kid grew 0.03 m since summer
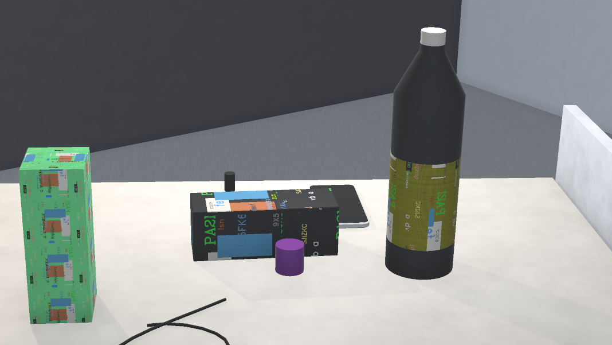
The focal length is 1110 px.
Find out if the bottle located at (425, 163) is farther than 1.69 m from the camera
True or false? false
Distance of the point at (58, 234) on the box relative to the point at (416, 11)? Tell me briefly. I get 3.72 m.
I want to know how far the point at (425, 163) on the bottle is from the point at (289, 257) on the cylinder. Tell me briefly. Estimated: 0.21 m.
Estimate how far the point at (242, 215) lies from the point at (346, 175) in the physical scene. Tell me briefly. Looks like 2.49 m.
